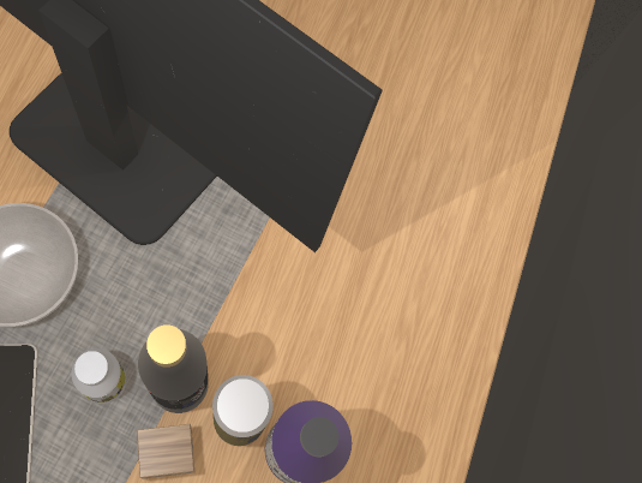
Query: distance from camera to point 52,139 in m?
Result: 0.918m
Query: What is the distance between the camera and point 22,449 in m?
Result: 0.825m
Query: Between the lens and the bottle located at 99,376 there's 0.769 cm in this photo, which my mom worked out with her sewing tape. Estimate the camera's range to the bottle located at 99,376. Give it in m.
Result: That 0.769 cm doesn't fit this picture. I'd estimate 0.769m.
